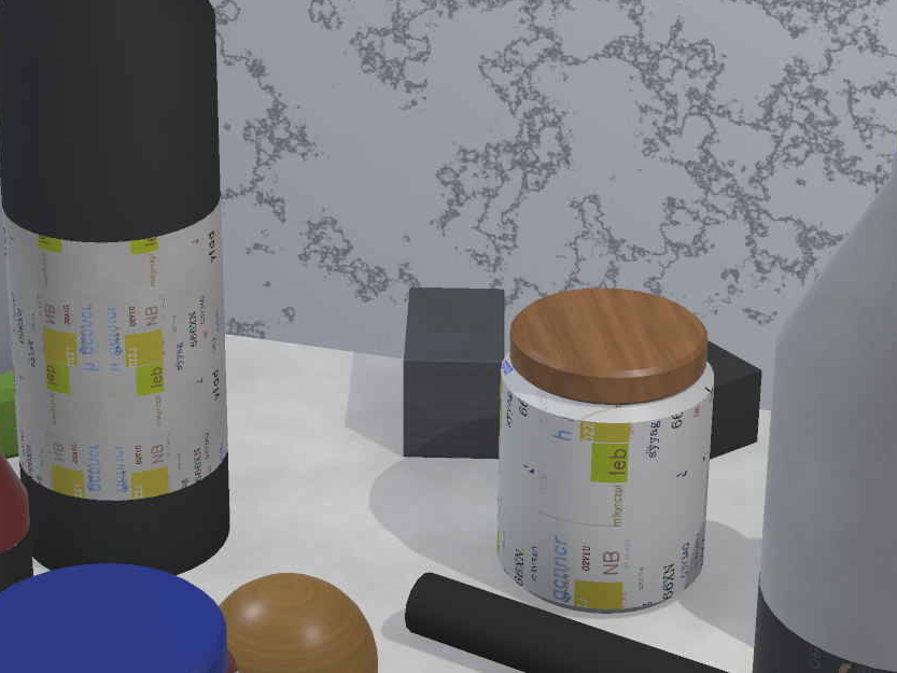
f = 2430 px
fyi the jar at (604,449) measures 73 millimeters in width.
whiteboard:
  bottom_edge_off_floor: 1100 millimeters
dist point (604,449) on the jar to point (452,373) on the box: 130 millimeters.
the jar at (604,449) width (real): 73 millimeters.
